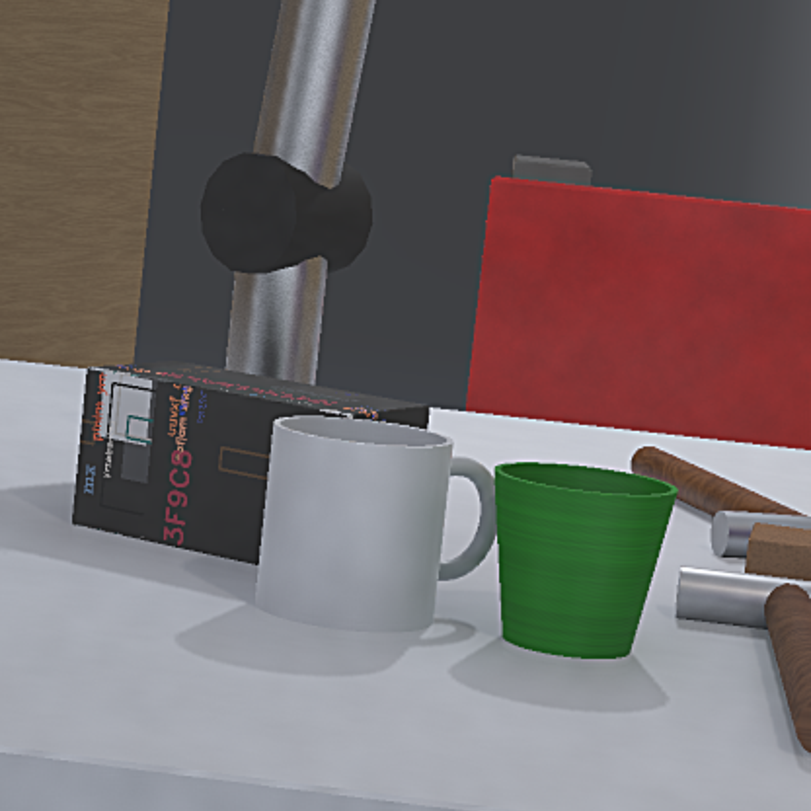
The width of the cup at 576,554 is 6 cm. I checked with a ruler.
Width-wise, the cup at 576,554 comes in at 6 cm.
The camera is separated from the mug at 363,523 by 110 cm.
